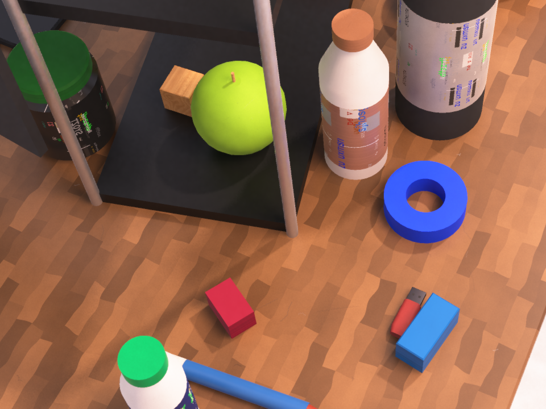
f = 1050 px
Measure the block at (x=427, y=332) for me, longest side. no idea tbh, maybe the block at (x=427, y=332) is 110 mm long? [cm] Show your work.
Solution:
Depth ≈ 77.6 cm
Opposite edges: (405, 362), (448, 301)
Size in the image = √((448 − 405)² + (362 − 301)²) = 75 px
True size = depth × size in the image ÷ focal length = 77.6 × 75 ÷ 1050 = 5.5 cm
